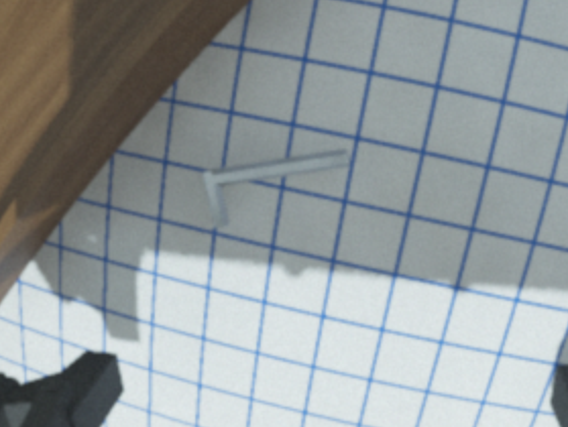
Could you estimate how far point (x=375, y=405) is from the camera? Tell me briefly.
Close to 5.5 inches.

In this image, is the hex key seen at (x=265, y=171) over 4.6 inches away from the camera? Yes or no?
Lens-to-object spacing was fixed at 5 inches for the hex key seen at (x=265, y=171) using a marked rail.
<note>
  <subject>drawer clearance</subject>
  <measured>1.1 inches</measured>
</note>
yes

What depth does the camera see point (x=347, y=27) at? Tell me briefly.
4.7 inches from the camera.

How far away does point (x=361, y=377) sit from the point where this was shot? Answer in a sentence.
The camera is 5.5 inches from point (x=361, y=377).

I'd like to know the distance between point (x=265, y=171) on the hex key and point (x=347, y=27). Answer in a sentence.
I get 1.4 inches.

